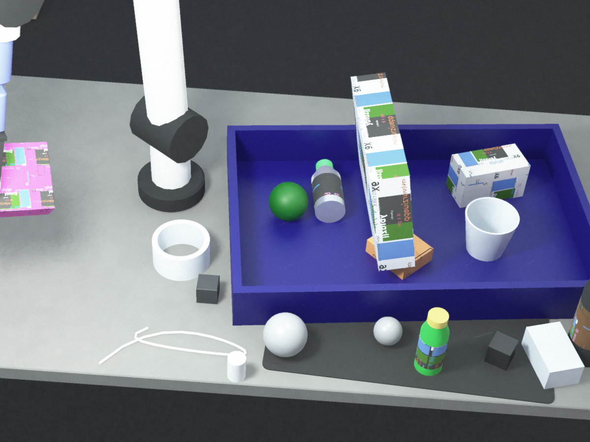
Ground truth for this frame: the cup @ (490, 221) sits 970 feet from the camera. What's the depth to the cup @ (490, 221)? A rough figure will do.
970 feet can't be right. It looks like about 6 feet.
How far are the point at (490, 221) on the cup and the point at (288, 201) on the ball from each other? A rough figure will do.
1 foot.
